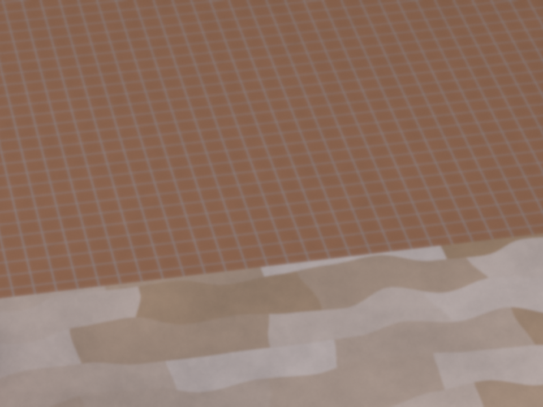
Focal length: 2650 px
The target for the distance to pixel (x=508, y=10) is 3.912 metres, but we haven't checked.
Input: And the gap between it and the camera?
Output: 2.802 metres
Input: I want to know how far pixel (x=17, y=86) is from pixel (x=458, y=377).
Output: 1.587 metres
